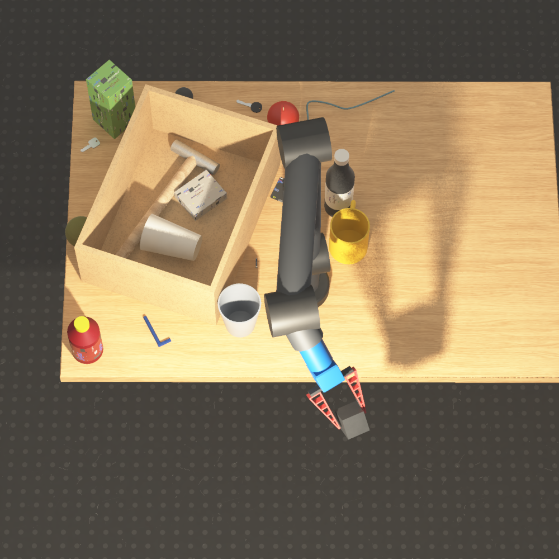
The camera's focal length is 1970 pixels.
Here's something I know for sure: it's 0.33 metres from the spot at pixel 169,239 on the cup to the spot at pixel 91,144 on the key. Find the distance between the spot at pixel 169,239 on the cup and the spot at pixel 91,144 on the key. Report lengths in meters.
Straight line: 0.33 metres.
